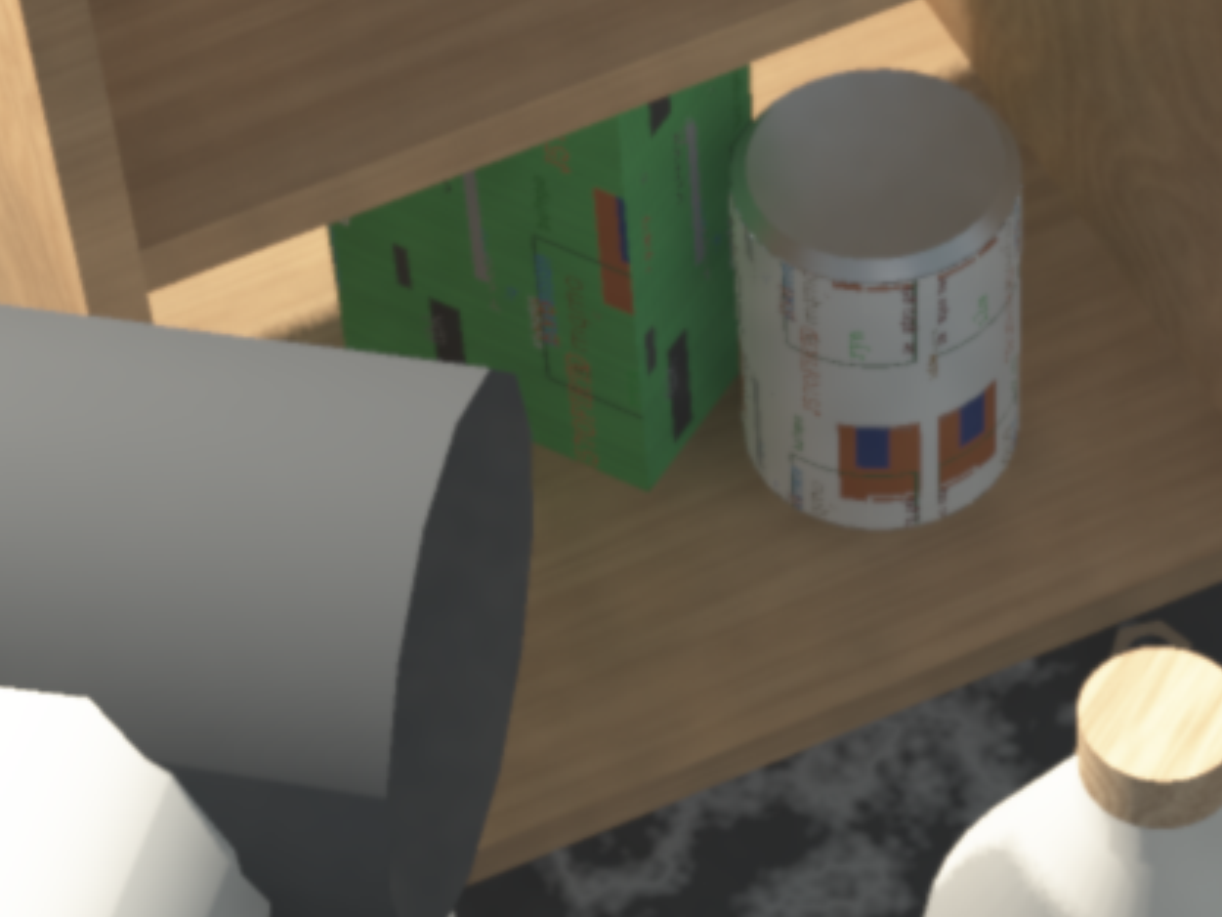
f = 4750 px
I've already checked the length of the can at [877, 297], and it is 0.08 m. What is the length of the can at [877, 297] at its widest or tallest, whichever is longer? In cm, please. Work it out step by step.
True span = 8.0 cm (from the question)
So the length is 8.0 cm.
